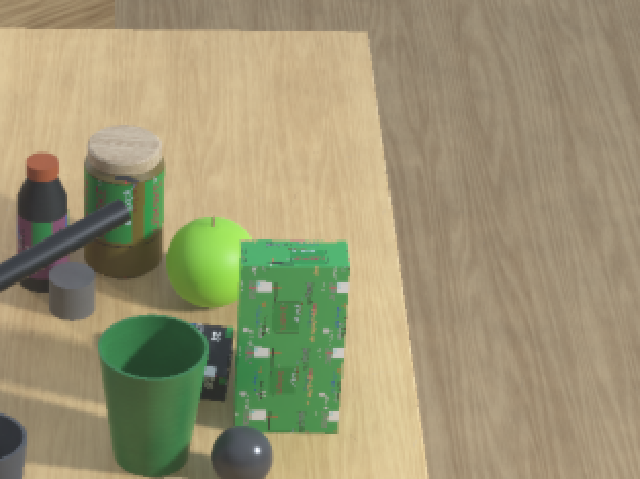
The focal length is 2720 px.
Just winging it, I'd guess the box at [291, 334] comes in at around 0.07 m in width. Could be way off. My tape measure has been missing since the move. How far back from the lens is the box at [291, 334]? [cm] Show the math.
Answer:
Actual size ≈ 8.8 cm
Edge pixels: (238, 334), (344, 338)
Apparent size = √((344 − 238)² + (338 − 334)²) = 106 px
Distance from the camera = focal length × actual size ÷ apparent size = 2720 × 8.8 ÷ 106 = 225.8 cm
